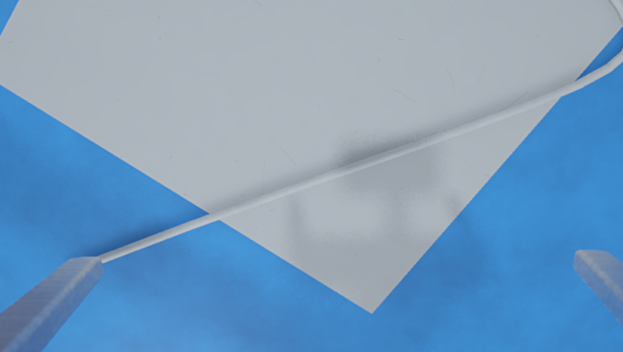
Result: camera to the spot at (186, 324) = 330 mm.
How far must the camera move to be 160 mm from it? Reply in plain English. Going by the figure you gave, it's 170 mm.
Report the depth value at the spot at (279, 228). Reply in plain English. The camera is 307 mm from the spot at (279, 228).
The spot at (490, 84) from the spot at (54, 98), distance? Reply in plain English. It comes to 240 mm.
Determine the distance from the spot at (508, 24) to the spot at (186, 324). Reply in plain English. 265 mm
